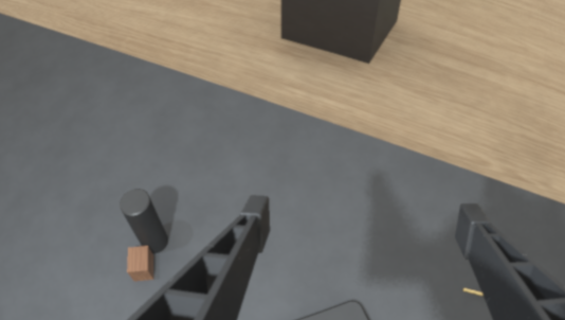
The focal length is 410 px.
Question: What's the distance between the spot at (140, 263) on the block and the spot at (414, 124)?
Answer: ~1356 mm

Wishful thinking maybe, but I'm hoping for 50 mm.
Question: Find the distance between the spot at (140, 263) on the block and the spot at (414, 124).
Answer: ~1356 mm

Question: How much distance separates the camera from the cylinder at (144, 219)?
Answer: ~393 mm

